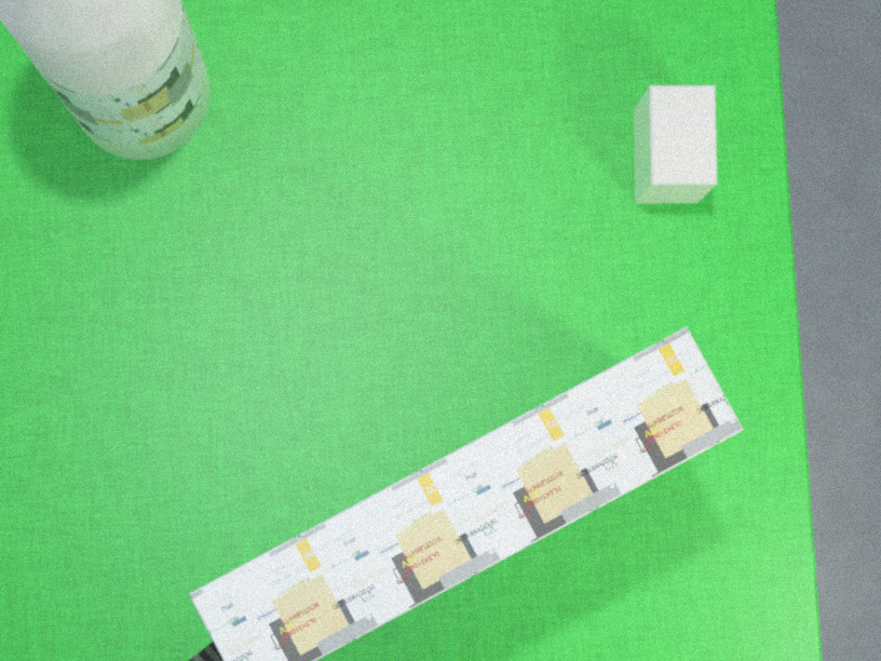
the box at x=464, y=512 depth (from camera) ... 78 centimetres
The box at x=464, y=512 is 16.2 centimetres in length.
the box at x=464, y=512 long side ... 16.2 centimetres
